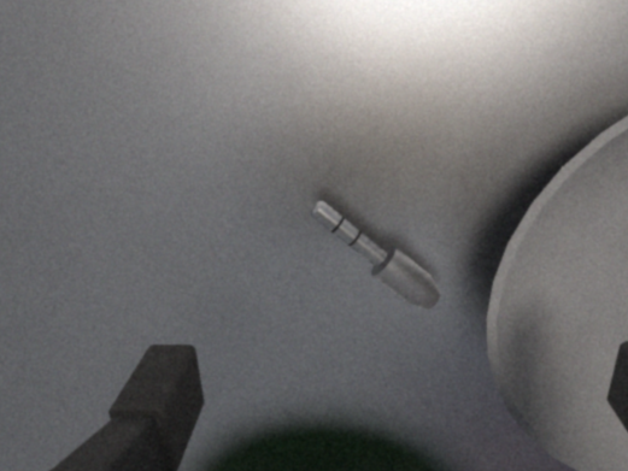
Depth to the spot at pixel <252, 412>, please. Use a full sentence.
The spot at pixel <252, 412> has a depth from the camera of 209 mm.

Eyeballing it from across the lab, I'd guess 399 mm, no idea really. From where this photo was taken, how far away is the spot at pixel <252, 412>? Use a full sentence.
Measured from the camera, the spot at pixel <252, 412> is 209 mm away.

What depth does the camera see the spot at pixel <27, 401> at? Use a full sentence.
The camera sees the spot at pixel <27, 401> at a depth of 217 mm.

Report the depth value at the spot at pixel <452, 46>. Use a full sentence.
Along the camera's viewing axis, the spot at pixel <452, 46> is 146 mm out.

